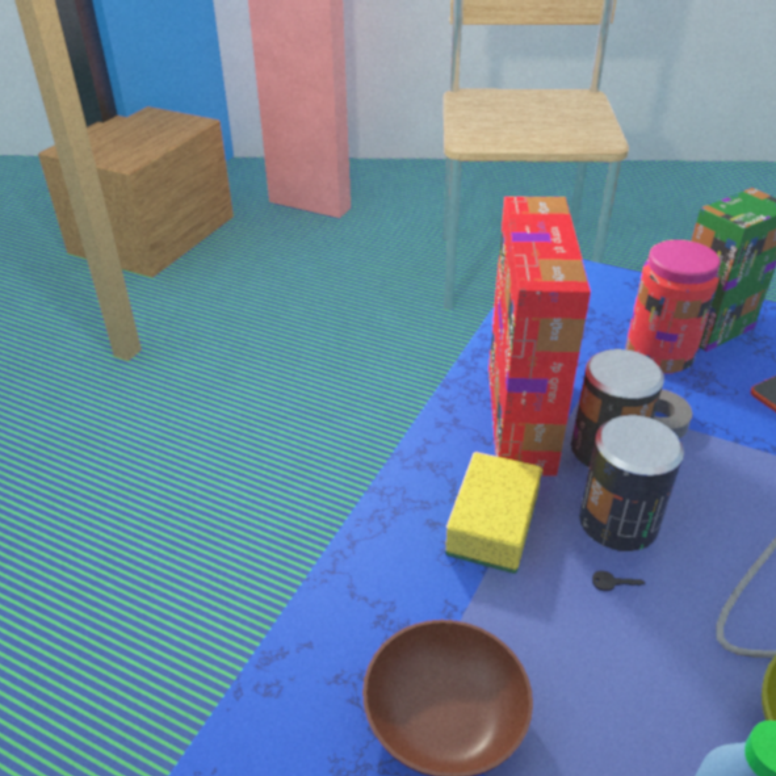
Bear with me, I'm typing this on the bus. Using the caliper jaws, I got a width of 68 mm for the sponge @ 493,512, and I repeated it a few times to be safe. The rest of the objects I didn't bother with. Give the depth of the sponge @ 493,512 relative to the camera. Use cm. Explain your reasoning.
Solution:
Actual size ≈ 6.8 cm (from the question)
Edges: (456, 501), (530, 521)
Apparent size = √((530 − 456)² + (521 − 501)²) = 77 px
Focal length ≈ 810 px
Depth = focal length × actual size ÷ apparent size = 810 × 6.8 ÷ 77 = 71.5 cm
